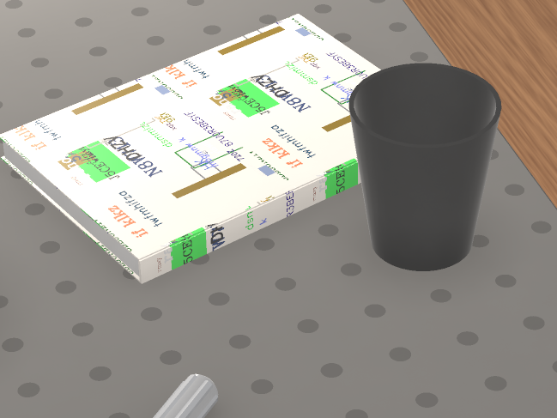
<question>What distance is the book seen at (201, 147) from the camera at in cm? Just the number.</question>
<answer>130.4</answer>
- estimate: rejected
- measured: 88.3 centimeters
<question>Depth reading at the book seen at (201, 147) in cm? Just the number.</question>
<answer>88.3</answer>
